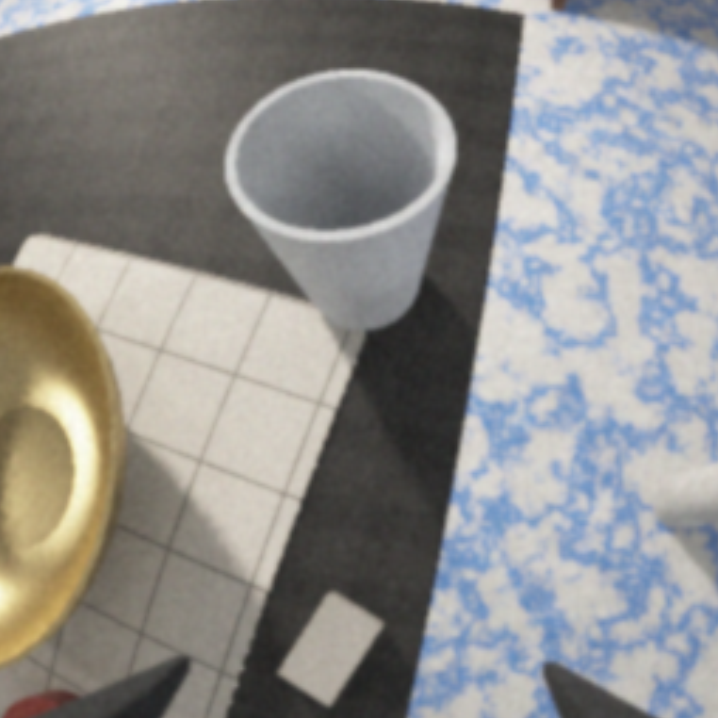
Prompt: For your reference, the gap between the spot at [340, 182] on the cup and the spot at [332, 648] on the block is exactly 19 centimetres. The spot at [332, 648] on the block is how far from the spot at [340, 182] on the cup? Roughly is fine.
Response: 19 centimetres

